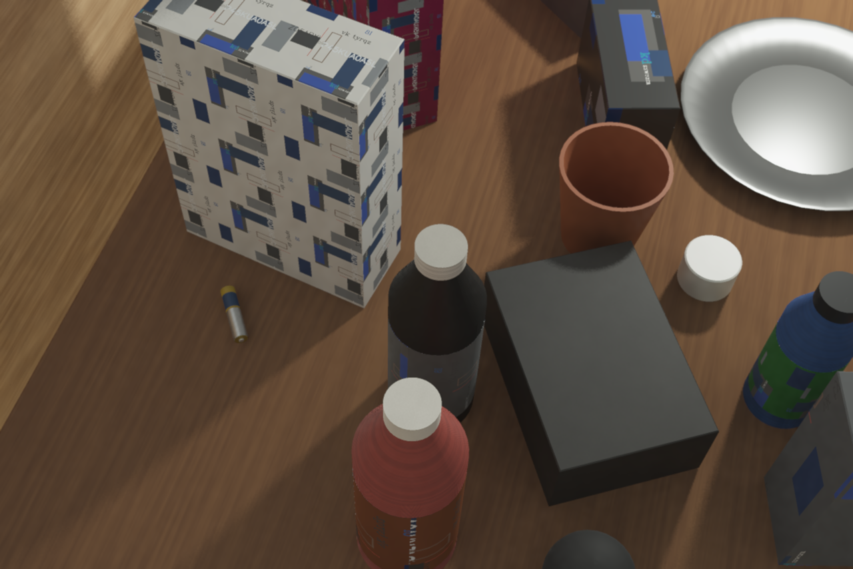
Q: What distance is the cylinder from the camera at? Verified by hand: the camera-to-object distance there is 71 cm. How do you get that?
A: Distance from the camera = 71.0 cm (from the question)
No estimate is needed, so the answer is 71.0 cm.
